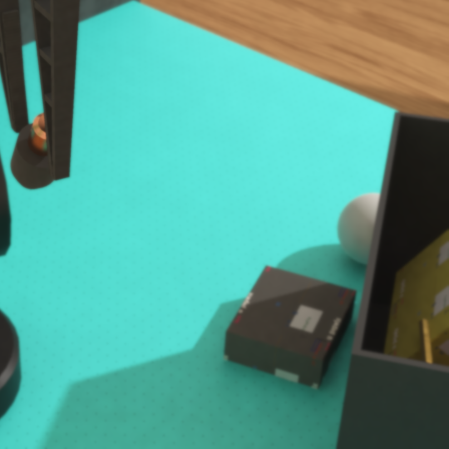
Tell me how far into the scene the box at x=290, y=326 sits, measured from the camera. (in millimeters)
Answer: about 804 millimetres
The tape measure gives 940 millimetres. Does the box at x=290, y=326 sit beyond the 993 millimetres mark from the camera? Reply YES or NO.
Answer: NO
